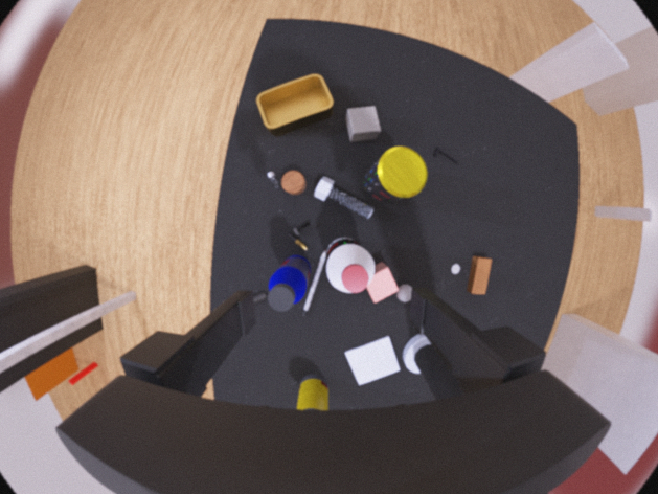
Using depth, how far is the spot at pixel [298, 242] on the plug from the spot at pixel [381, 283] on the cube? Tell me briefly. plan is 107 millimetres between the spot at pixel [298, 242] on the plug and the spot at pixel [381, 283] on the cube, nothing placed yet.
roughly 152 millimetres
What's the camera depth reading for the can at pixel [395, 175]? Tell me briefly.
Roughly 286 millimetres from the viewpoint.
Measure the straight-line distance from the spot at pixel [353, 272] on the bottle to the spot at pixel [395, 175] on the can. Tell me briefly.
They're about 131 millimetres apart.
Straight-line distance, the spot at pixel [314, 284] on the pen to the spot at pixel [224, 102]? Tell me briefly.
I get 1407 millimetres.
